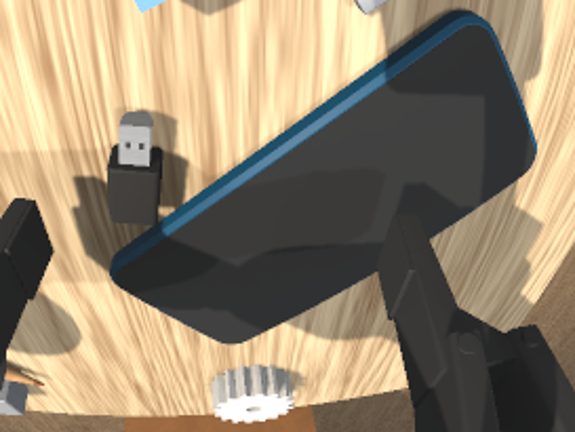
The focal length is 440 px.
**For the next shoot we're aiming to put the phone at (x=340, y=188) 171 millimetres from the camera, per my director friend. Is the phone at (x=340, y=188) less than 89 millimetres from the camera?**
nope

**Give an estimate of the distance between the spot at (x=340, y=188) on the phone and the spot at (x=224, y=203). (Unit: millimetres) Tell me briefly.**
Somewhere around 34 millimetres.

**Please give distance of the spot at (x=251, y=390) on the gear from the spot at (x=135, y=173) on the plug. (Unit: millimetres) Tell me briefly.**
About 138 millimetres.

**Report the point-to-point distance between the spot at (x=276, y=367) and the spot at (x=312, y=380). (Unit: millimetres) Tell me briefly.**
Somewhere around 30 millimetres.

